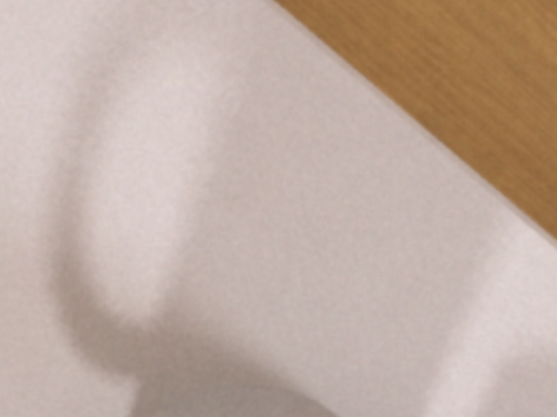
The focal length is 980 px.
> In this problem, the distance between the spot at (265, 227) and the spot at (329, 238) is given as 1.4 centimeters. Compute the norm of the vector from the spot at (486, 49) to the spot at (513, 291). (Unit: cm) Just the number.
54.4
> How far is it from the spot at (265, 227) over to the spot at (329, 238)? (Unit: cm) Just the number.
1.4
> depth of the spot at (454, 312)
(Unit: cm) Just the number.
22
